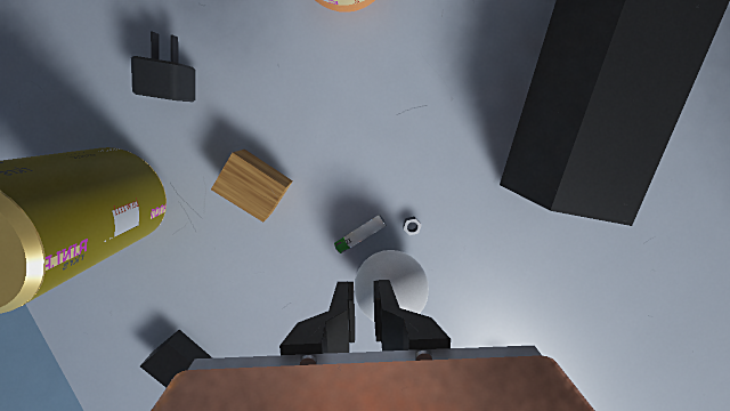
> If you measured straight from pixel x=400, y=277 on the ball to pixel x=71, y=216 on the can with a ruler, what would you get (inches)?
7.6in
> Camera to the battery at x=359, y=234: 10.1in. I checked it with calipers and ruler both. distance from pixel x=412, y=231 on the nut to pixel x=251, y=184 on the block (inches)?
5.1in
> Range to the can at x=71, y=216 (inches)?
6.8in
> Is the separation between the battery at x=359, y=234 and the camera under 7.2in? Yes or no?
no
